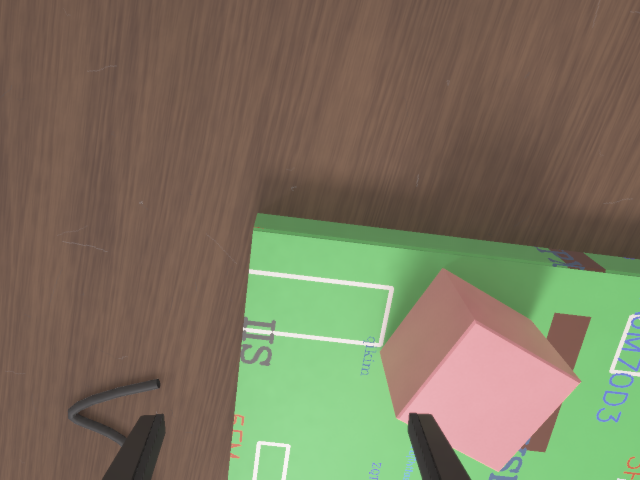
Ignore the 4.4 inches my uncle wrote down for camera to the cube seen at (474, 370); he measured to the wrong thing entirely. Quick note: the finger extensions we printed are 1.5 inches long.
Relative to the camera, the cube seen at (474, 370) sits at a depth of 6.8 inches.
